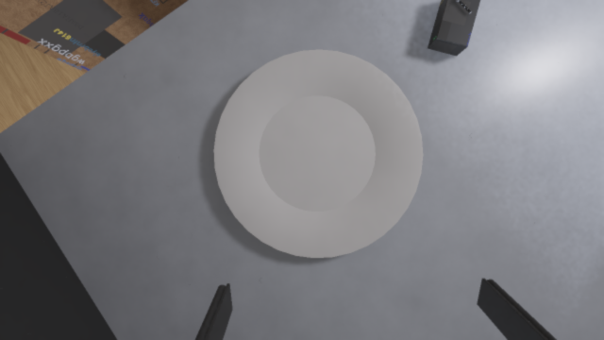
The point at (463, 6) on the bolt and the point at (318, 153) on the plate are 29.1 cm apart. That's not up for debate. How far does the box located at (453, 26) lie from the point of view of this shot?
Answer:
36.2 cm
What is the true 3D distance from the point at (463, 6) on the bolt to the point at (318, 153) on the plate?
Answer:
29.1 cm
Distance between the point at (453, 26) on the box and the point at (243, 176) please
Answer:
37.2 cm
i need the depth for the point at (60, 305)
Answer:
35.6 cm
